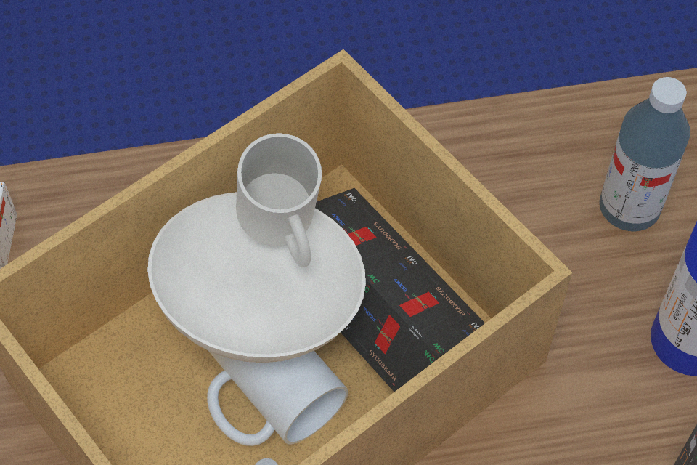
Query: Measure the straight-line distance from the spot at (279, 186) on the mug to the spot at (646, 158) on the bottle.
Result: ~33.4 cm
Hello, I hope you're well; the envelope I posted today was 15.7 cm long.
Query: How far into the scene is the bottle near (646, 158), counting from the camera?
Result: Somewhere near 124.3 cm.
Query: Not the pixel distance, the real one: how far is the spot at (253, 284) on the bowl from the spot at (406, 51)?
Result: About 117.3 cm, straight-line.
